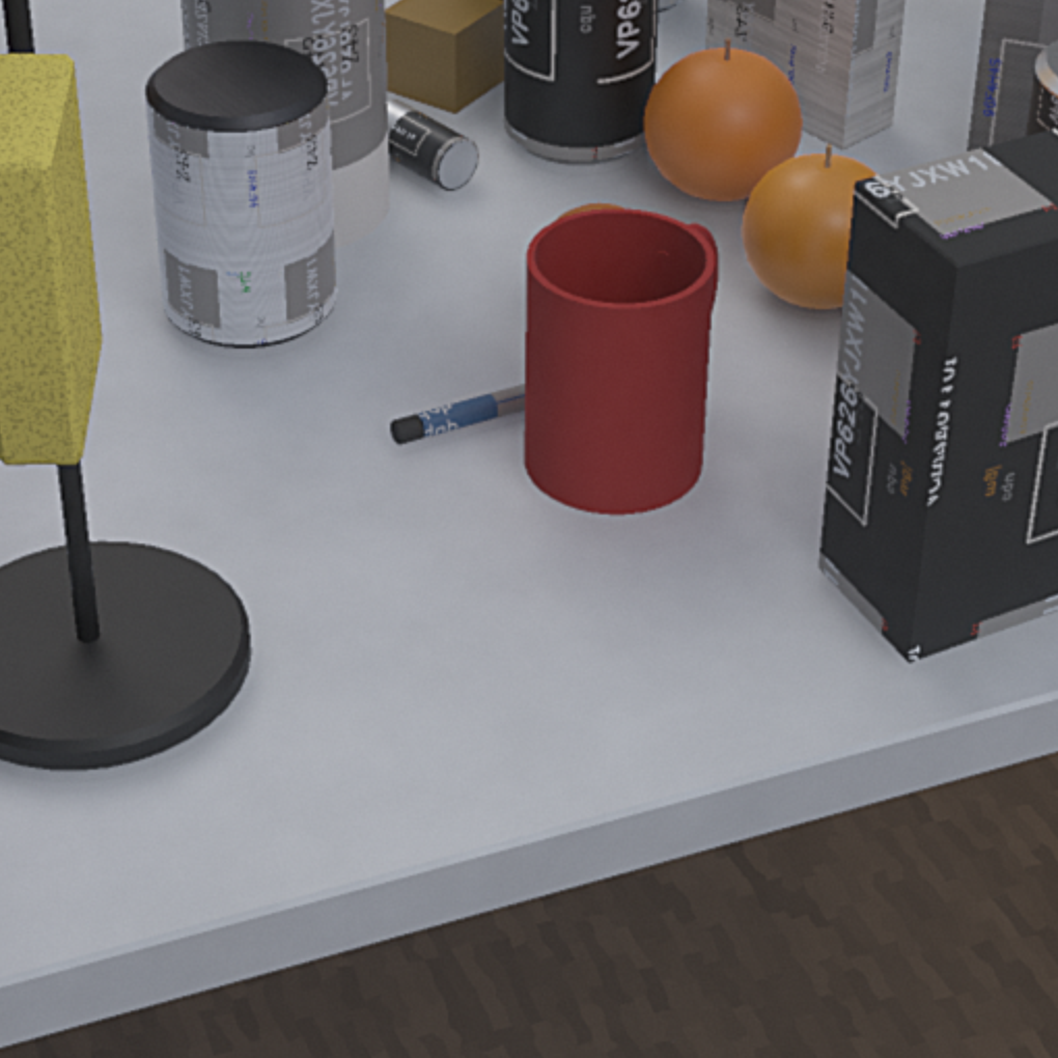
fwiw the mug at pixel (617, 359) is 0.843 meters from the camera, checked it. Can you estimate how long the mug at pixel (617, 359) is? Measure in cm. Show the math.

Distance from the camera = 84.3 cm (from the question)
Opposite edges: (608, 514), (626, 209)
Size in the image = sqrt((626 - 608)^2 + (514 - 209)^2) = 306 px
Focal length: about 2540 px
Real size = distance from the camera * size in the image / focal length = 84.3 * 306 / 2540 = 10.2 cm
